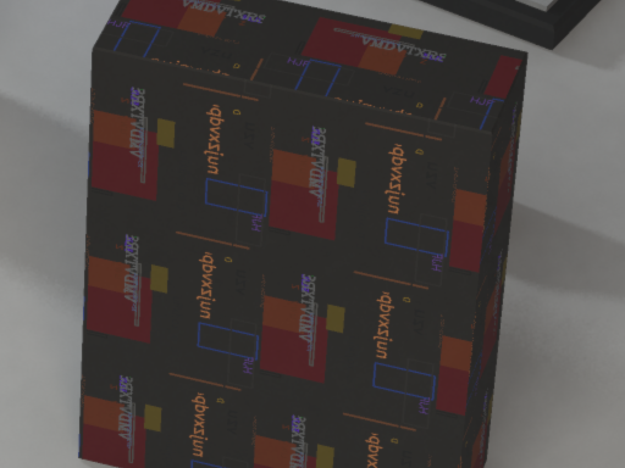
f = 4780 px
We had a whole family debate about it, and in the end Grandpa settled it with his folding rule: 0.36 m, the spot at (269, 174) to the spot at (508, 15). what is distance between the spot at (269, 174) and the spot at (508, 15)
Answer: 0.36 m.
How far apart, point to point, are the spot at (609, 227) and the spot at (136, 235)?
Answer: ~0.28 m.
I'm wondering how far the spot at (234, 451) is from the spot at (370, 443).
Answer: ~0.06 m.
